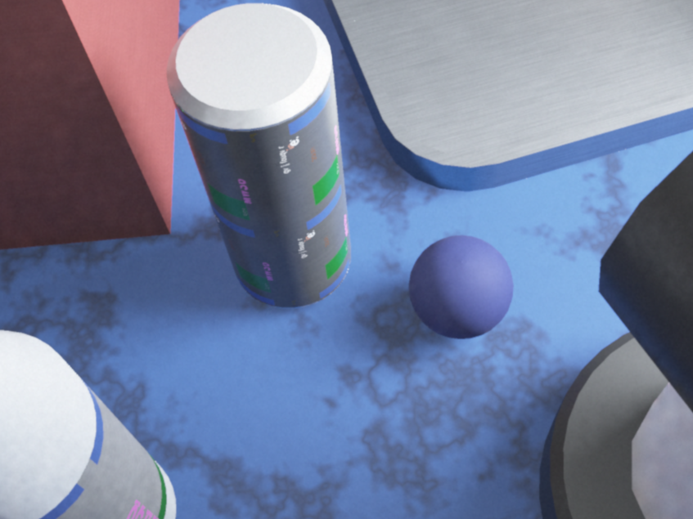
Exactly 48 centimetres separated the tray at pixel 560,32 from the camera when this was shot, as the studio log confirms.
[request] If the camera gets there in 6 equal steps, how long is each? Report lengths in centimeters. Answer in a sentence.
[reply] Going by the figure you gave, it's 8 centimetres.
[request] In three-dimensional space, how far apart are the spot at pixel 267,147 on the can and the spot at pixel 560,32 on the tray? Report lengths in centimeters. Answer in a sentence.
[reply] It comes to 25.9 centimetres.
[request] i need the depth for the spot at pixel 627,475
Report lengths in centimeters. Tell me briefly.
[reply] 32.2 centimetres.
